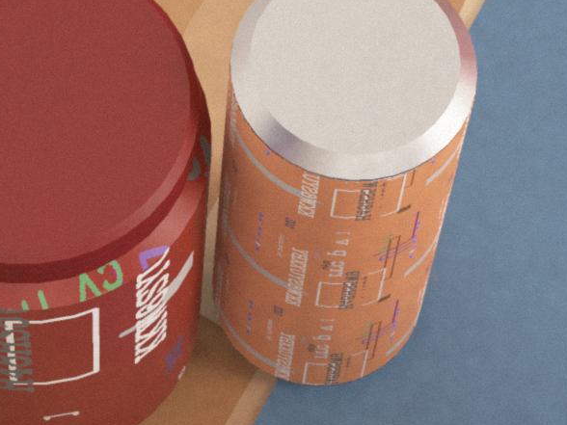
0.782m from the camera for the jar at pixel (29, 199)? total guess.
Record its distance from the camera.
0.629m
